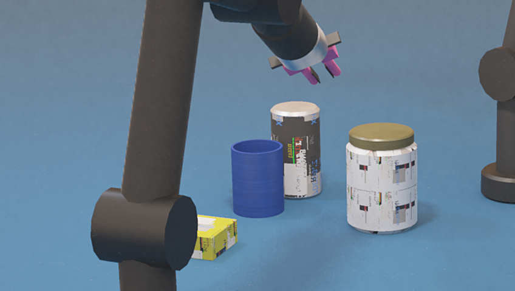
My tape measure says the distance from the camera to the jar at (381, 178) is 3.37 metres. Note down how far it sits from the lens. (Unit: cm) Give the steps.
Depth = 337.0 cm (given)
Answer: 337.0 cm
